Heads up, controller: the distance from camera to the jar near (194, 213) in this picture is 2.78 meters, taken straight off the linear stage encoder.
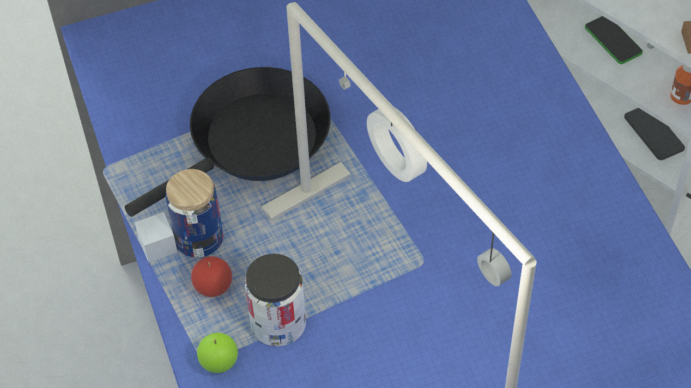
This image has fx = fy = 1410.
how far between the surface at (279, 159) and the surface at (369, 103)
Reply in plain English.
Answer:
It comes to 0.25 meters.
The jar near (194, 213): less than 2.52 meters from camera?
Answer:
No
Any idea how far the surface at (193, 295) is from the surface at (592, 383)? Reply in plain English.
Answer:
I get 0.81 meters.
